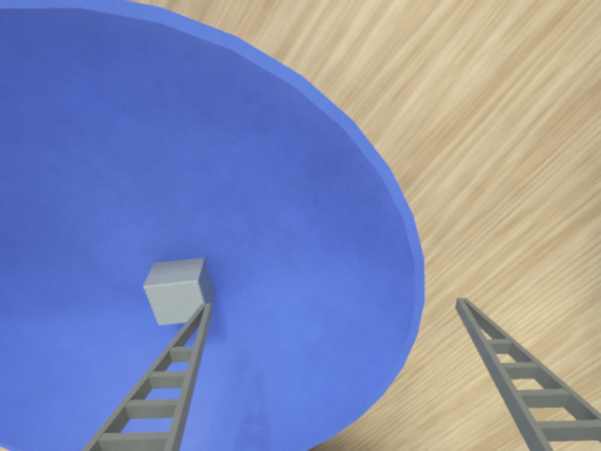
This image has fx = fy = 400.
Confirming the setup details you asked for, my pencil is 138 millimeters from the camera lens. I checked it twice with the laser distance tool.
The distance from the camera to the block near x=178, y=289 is 161 millimeters.
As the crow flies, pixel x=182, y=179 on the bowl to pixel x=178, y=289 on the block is 44 millimeters.
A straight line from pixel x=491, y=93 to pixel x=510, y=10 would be 27 millimeters long.
